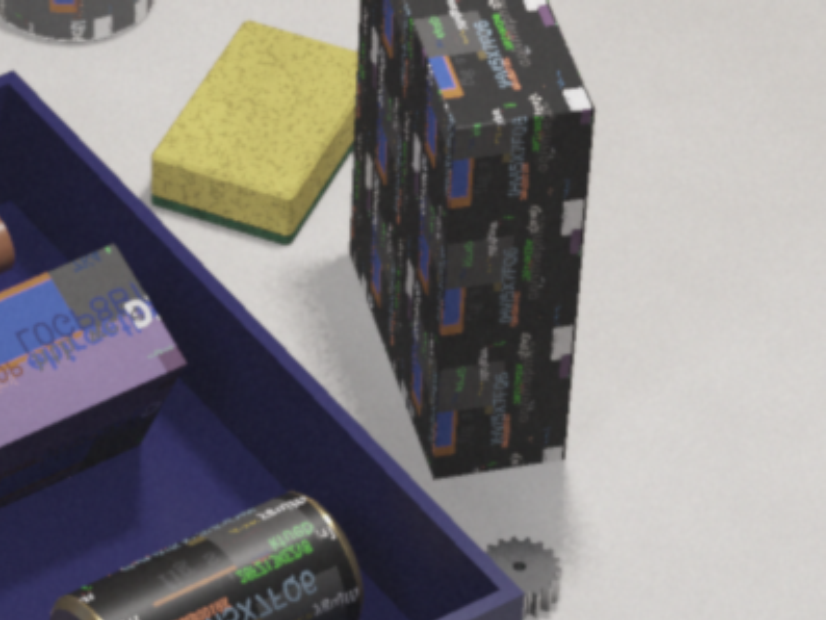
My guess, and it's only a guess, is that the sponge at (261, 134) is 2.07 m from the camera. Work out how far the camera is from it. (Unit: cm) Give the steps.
Physical size ≈ 8.2 cm
Opposite edges: (184, 106), (349, 157)
Apparent size = √((349 - 184)² + (157 - 106)²) = 173 px
Focal length ≈ 5150 px
Depth = focal length · physical size / apparent size = 5150 · 8.2 / 173 = 244.1 cm
